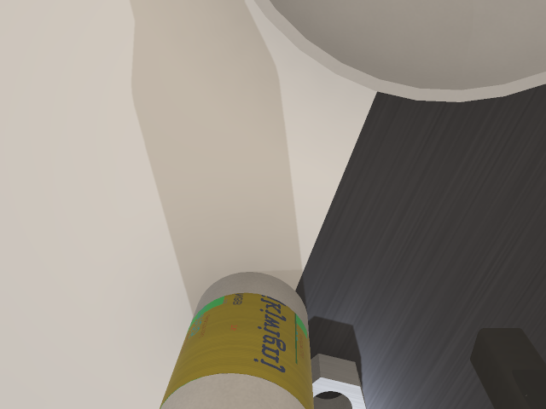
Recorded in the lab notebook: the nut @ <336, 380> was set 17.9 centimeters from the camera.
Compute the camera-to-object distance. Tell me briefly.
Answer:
Depth: 17.9 centimeters.
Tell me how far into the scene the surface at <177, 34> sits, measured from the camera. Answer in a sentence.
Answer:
It's 15.2 centimeters away.
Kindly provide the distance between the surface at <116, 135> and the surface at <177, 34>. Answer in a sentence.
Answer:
I get 4.3 centimeters.
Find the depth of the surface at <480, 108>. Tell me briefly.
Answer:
15.7 centimeters from the camera.
